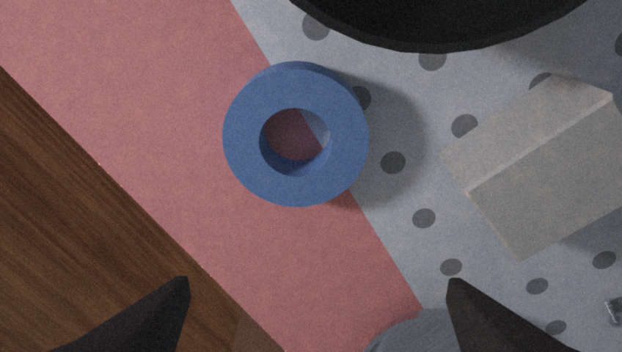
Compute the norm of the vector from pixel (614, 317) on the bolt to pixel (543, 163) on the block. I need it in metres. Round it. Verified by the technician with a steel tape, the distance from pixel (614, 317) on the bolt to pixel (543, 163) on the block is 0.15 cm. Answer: About 0.15 metres, going by the photo. Is 0.15 cm a typo?
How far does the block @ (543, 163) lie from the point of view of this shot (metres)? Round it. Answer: 0.15 metres.
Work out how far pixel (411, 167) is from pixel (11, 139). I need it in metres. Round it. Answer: 0.46 metres.
